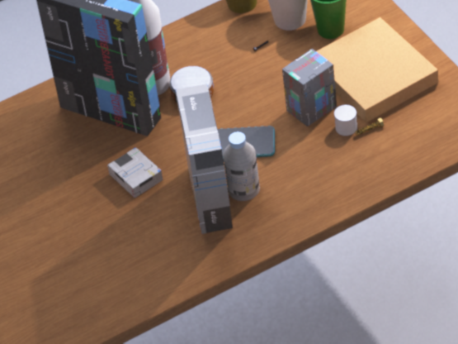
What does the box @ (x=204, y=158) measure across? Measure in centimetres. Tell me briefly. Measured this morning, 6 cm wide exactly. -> 6 cm wide.
